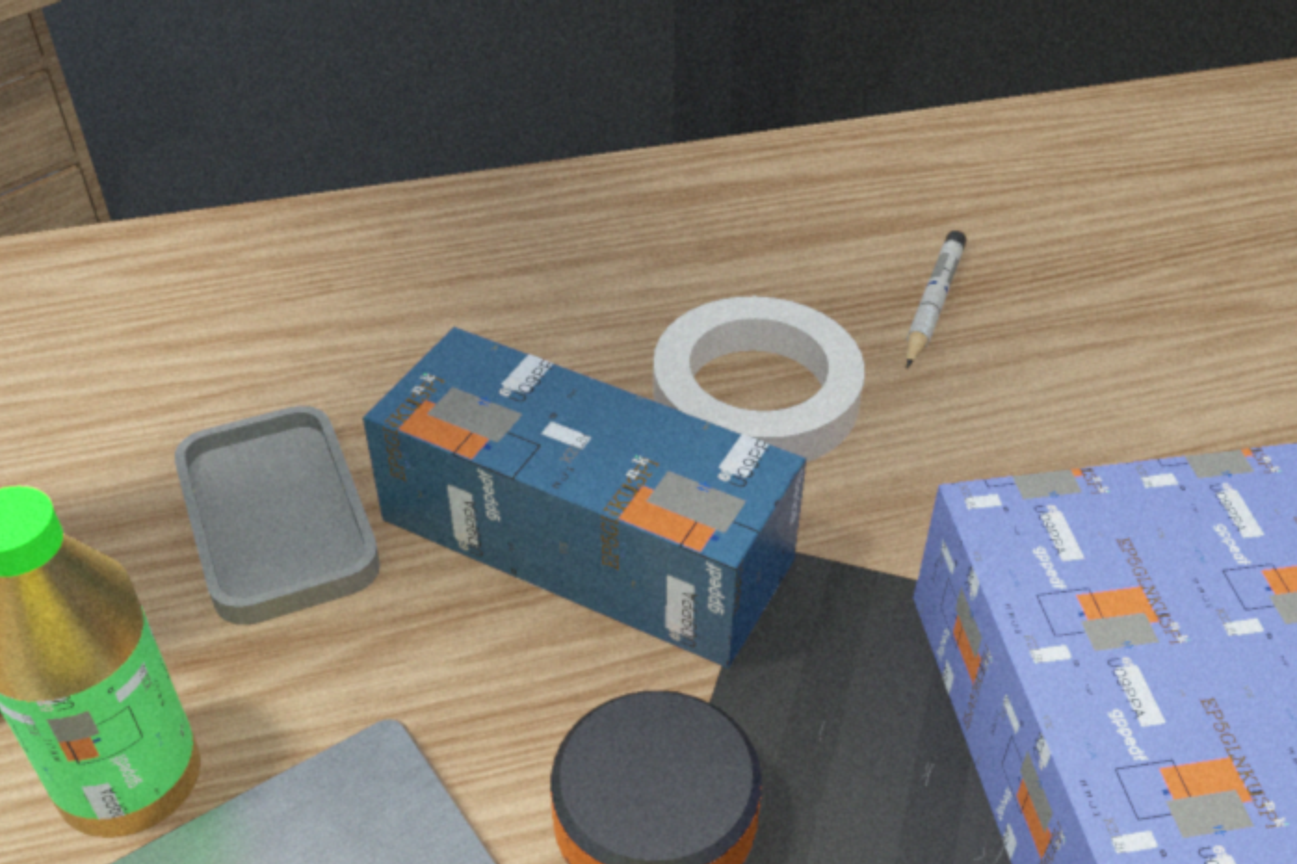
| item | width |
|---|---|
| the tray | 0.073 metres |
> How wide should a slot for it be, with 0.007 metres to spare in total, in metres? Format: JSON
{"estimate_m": 0.08}
